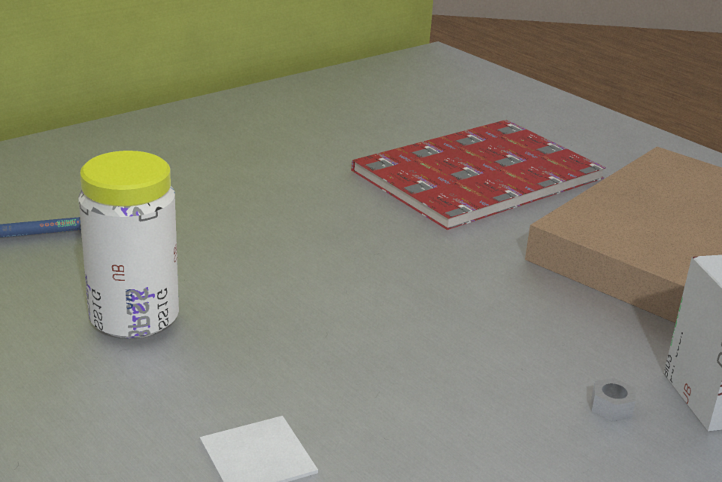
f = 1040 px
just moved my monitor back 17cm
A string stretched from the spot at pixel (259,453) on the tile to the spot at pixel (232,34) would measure 64.4cm.
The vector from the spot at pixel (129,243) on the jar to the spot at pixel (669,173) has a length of 49.9cm.
